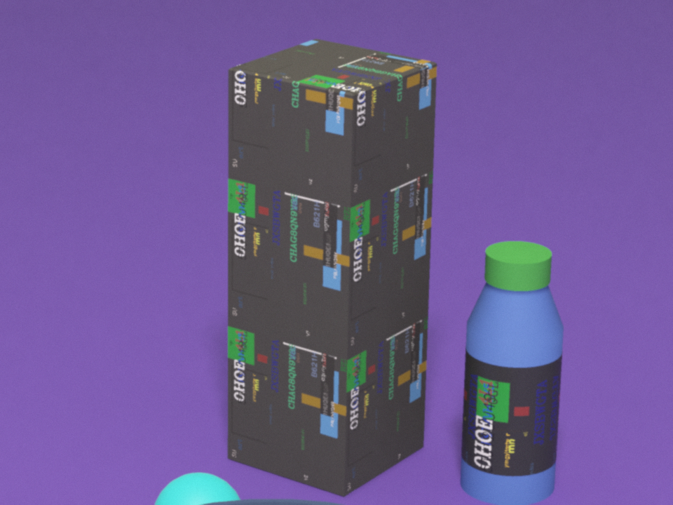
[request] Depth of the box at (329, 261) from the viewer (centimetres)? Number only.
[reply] 99.6
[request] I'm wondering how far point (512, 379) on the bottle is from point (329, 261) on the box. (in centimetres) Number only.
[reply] 9.9
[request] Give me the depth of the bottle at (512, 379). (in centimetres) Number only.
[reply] 100.4
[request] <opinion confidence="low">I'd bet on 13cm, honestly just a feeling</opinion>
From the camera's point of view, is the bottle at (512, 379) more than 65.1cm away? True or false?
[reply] True.
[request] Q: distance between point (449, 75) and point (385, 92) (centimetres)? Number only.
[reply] 73.9
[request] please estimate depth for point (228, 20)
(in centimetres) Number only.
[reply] 186.6
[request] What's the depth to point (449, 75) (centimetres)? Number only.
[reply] 171.8
